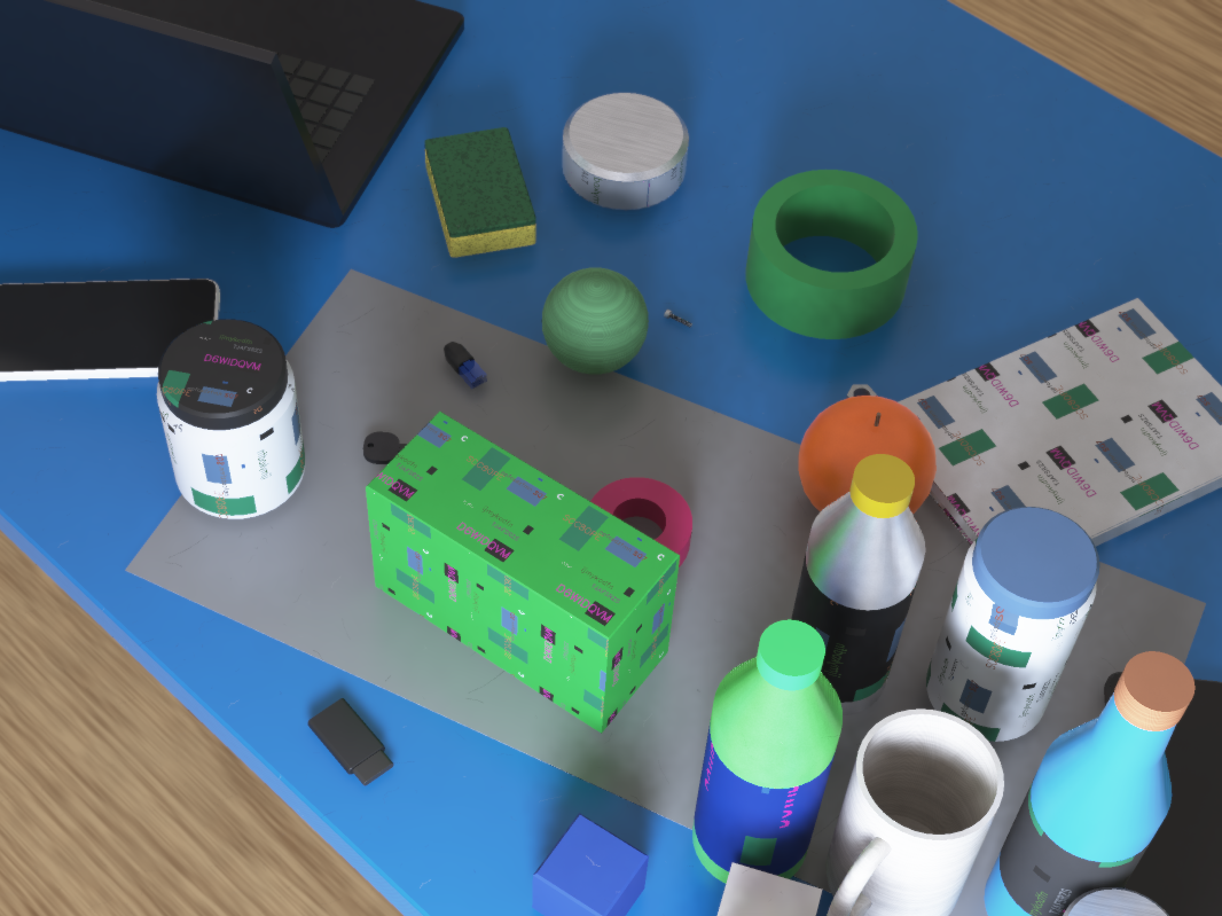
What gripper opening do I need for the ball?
~65 mm.

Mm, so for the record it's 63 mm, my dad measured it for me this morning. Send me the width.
63 mm.

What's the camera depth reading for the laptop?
~1167 mm.

